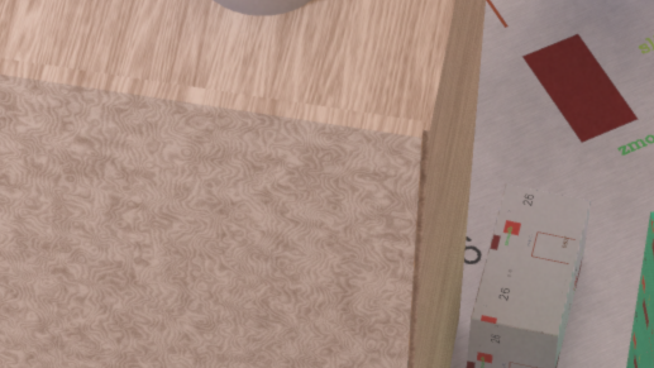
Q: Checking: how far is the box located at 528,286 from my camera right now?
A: 2.61 m
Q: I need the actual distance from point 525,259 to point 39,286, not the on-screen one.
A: 0.55 m
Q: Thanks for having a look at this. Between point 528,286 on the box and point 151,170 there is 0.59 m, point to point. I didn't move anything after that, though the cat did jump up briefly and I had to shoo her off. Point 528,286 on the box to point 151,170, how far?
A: 0.59 m
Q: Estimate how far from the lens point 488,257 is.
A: 2.54 m
